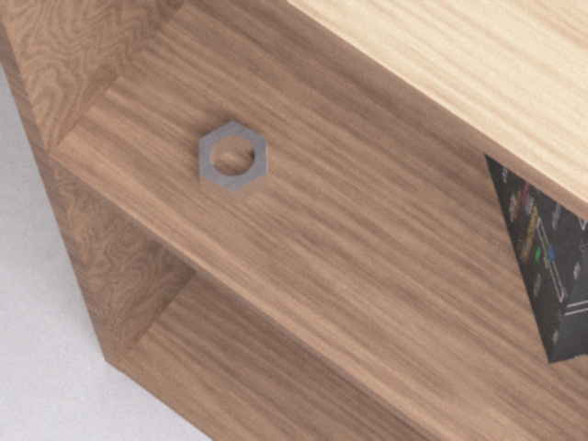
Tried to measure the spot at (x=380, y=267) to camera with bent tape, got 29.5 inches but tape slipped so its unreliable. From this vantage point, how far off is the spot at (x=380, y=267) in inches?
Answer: 29.1
